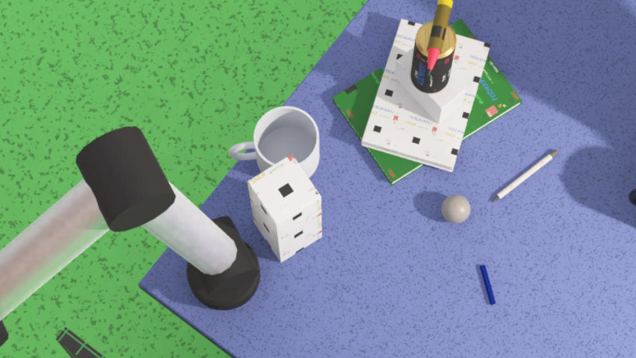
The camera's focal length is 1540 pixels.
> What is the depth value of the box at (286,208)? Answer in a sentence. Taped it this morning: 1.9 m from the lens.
That's 1.9 m.
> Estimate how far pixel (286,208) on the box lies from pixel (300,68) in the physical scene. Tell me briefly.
Straight line: 1.18 m.
